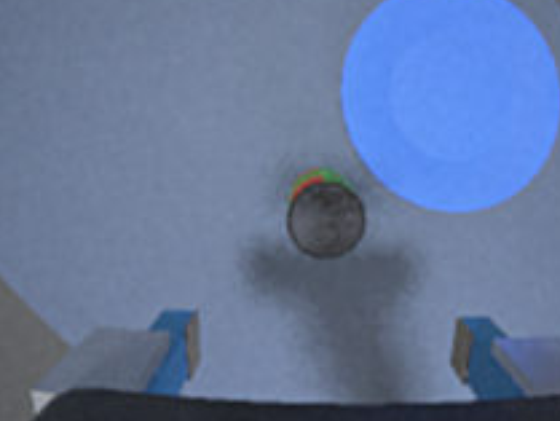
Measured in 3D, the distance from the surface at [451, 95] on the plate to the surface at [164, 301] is 39.2 centimeters.
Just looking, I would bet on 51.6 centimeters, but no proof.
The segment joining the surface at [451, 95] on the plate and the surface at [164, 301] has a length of 39.2 centimeters.
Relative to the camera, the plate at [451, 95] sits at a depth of 48.1 centimeters.
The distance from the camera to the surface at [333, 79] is 48.8 centimeters.
